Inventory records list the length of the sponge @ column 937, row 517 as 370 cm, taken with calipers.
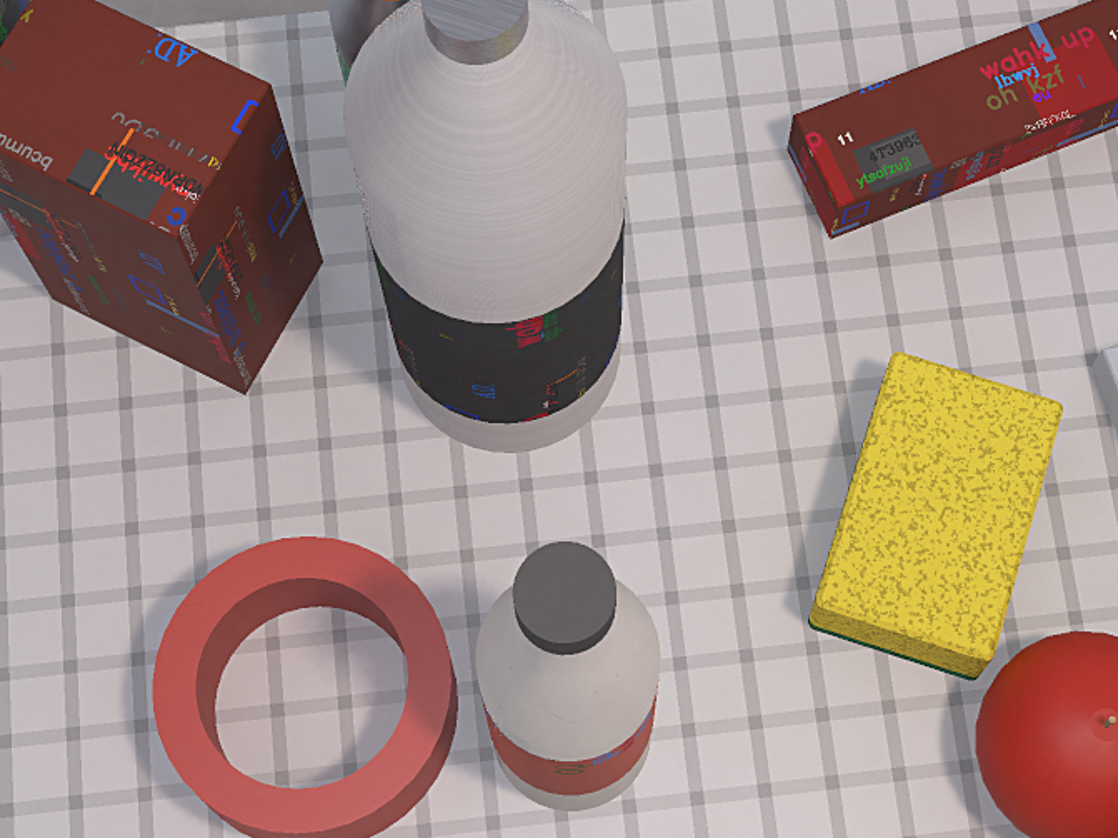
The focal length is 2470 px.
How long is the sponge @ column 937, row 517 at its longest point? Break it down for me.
370 cm can't be right, so I'll go by the picture.
Depth ~ 93.1 cm
Edges: (895, 655), (981, 378)
Size in the image = sqrt((981 - 895)**2 + (655 - 378)**2) = 290 px
Real size = depth * size in the image / focal length = 93.1 * 290 / 2470 = 10.9 cm
